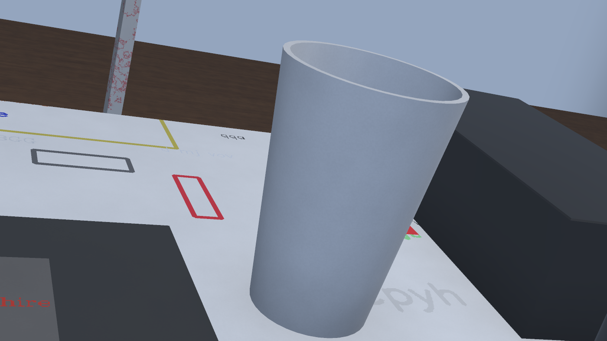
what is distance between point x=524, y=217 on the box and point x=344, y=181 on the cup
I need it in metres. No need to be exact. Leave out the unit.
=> 0.13
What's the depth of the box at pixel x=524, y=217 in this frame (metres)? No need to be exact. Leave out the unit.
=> 0.38
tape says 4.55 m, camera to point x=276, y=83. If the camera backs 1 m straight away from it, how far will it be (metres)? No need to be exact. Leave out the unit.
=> 5.55
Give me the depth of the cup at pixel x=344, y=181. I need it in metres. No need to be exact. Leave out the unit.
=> 0.29
